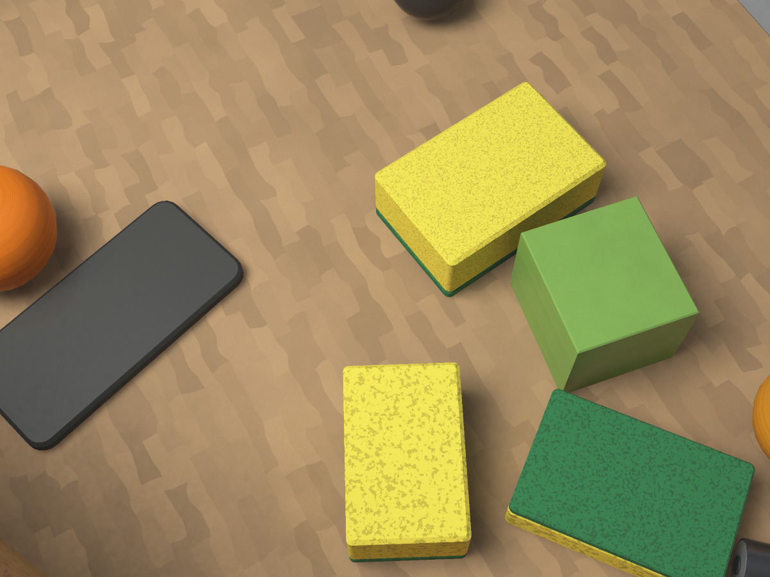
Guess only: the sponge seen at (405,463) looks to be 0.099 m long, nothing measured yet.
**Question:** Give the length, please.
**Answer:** Maybe 0.092 m.

